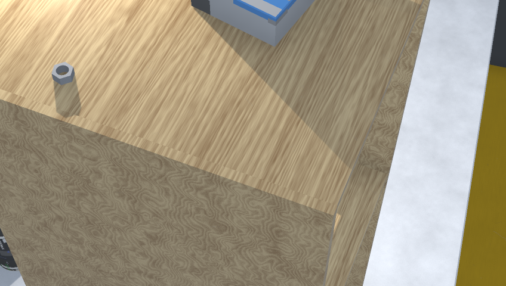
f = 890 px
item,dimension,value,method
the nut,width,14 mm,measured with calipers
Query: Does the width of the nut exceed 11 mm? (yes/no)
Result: Yes.
